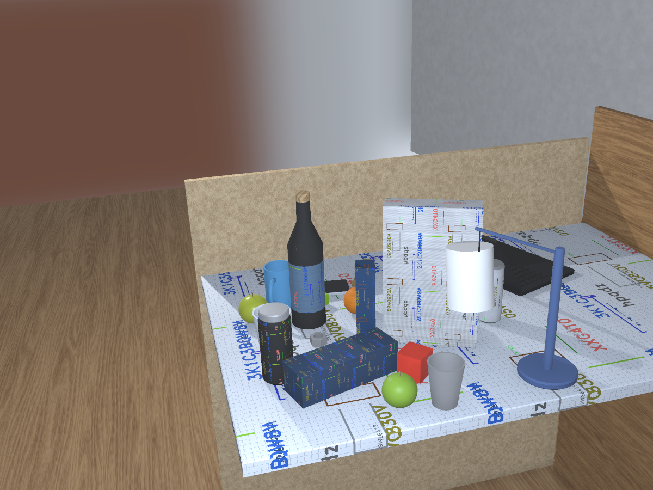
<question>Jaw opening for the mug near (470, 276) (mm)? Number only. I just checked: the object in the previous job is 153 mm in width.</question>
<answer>80</answer>
